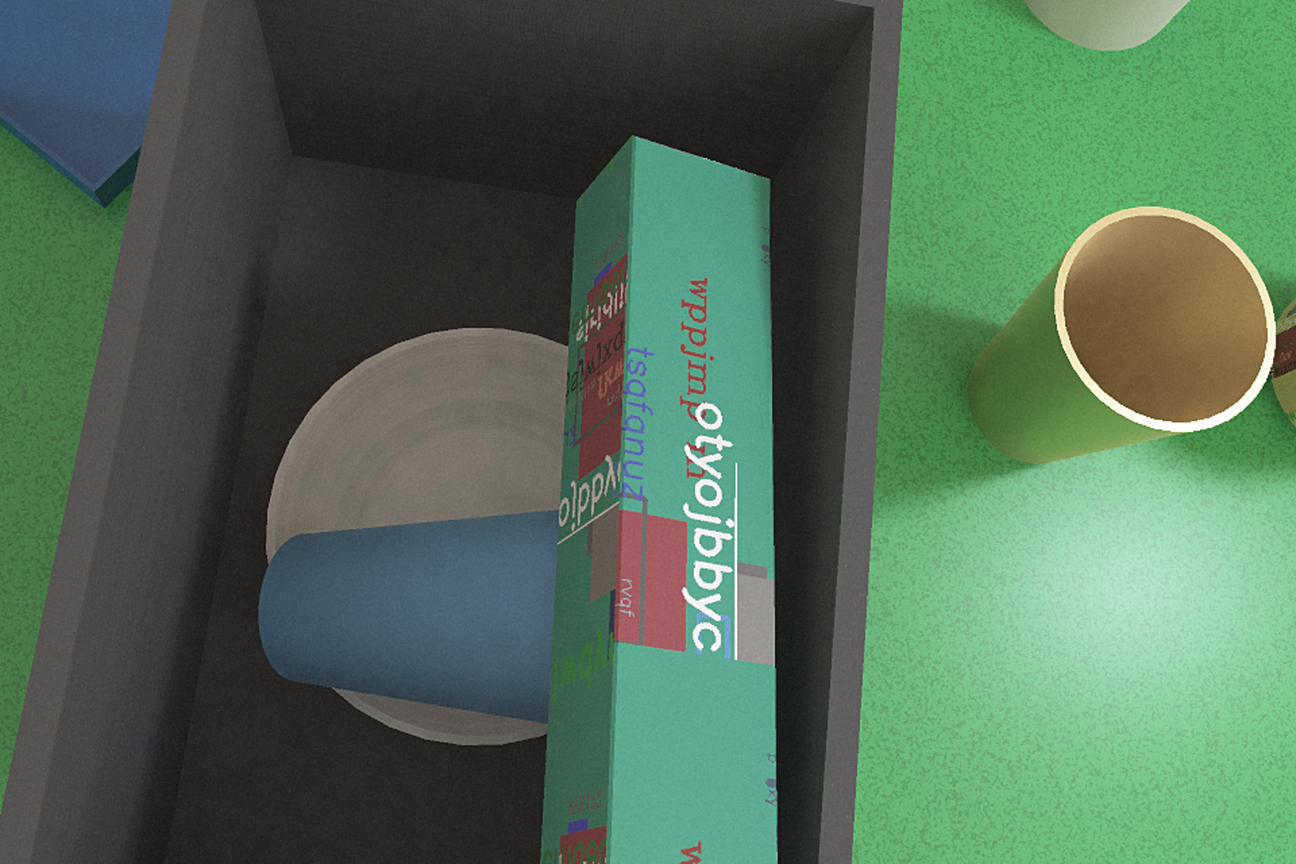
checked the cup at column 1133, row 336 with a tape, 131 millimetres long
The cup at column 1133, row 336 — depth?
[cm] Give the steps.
Real size = 13.1 cm (as stated)
Edges: (976, 360), (1267, 296)
Size in pixels = sqrt((1267 - 976)**2 + (360 - 296)**2) = 298 px
Focal length ~ 1340 px
Depth = focal length * real size / size in pixels = 1340 * 13.1 / 298 = 58.9 cm
